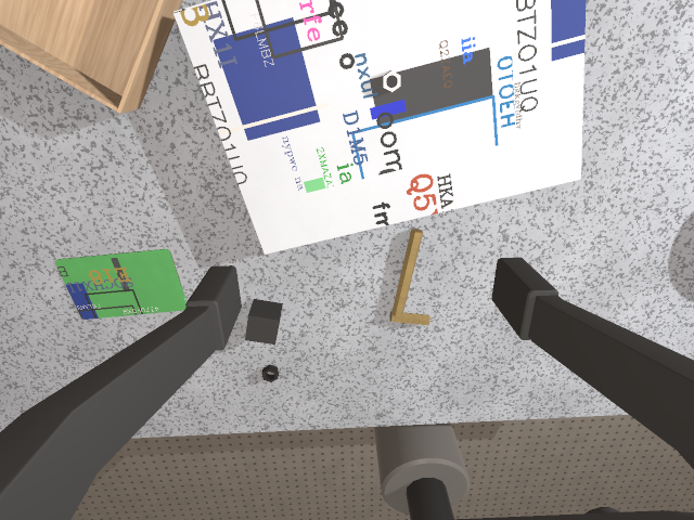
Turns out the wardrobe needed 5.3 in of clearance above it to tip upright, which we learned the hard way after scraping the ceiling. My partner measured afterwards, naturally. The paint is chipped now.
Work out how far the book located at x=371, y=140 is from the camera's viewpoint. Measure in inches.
about 9.4 in
